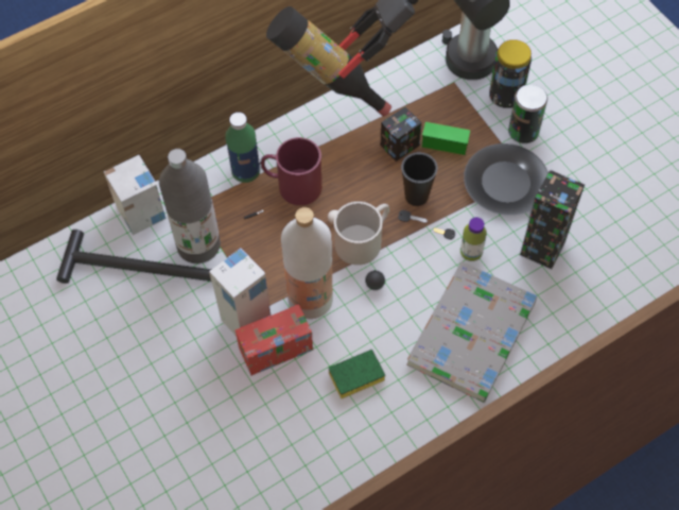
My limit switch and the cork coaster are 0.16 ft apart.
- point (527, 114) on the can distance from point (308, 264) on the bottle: 2 ft
